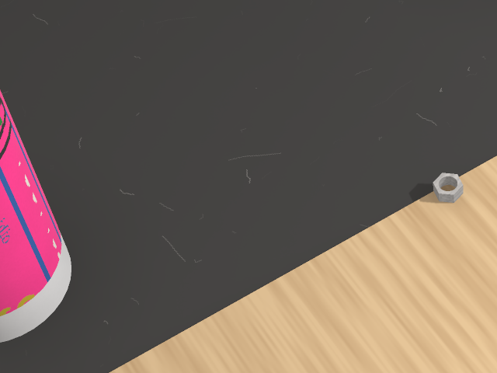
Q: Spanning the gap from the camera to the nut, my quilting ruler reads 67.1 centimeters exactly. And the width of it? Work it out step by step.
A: Distance from the camera = 67.1 cm (your figure)
Edges: (433, 187), (463, 187)
Apparent span = 463 - 433 = 30 px
Focal length: about 1330 px
Physical span = distance from the camera * apparent span / focal length = 67.1 * 30 / 1330 = 1.5 cm
